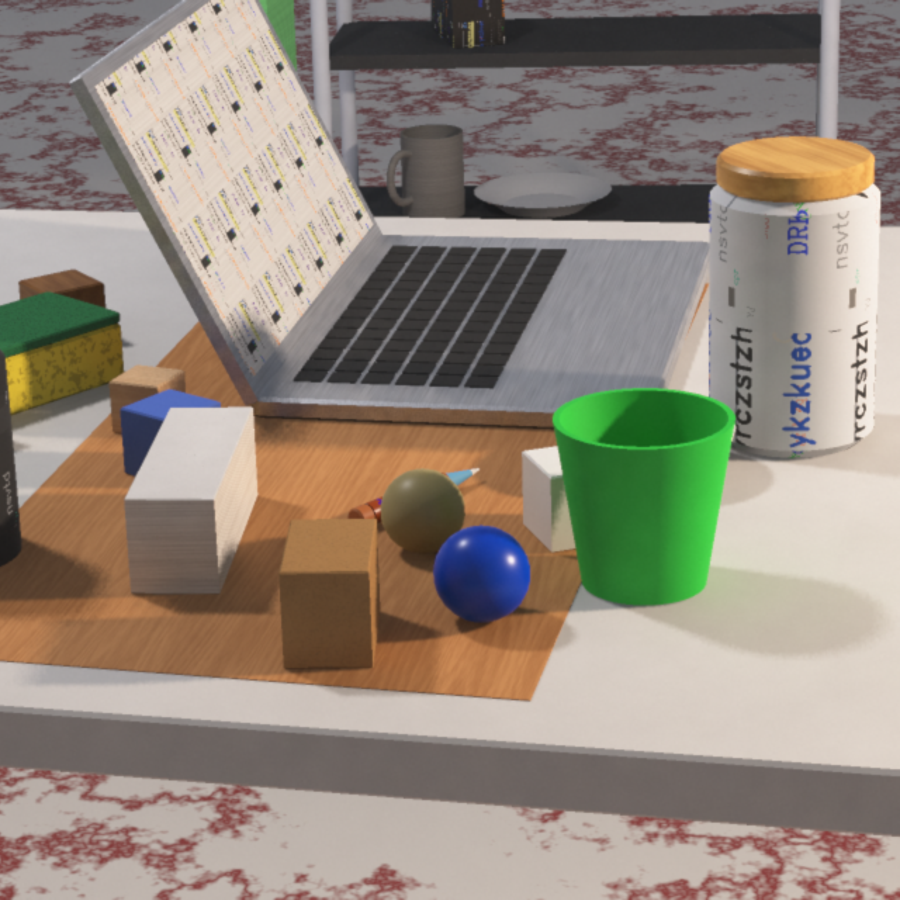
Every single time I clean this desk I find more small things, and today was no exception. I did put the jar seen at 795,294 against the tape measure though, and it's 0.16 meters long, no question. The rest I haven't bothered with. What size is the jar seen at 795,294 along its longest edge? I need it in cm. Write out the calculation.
Real size = 16.0 cm (your figure)
No estimate is needed, so the answer is 16.0 cm.
